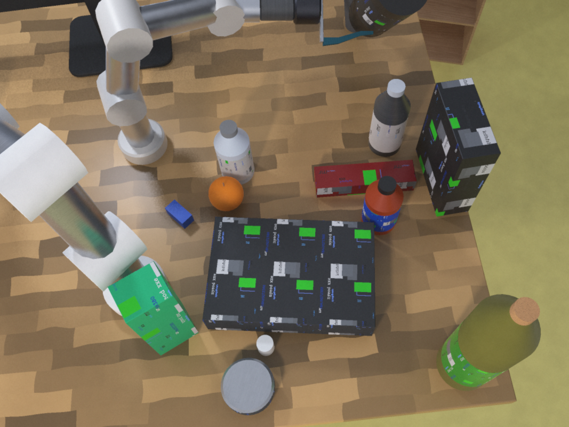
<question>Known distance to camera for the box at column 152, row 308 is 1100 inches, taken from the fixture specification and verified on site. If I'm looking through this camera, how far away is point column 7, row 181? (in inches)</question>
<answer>25.5 inches</answer>
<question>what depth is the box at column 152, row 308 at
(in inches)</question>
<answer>I think there's been a mix-up: it looks like 31.2 inches, not 1100 inches.</answer>
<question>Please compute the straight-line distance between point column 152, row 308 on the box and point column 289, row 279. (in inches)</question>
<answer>9.8 inches</answer>
